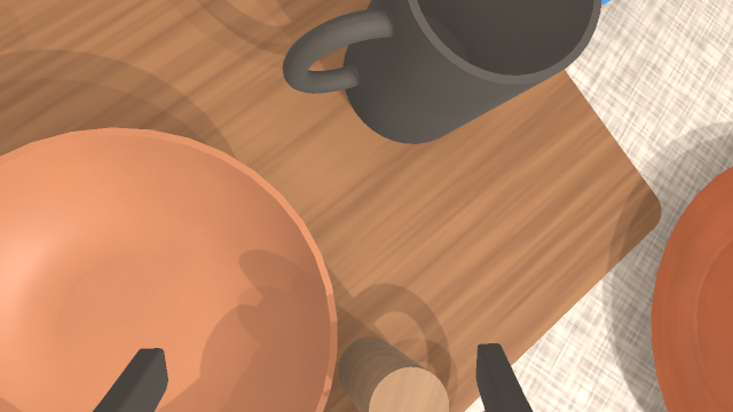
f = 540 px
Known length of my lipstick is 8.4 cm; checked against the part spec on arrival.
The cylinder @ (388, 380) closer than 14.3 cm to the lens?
no
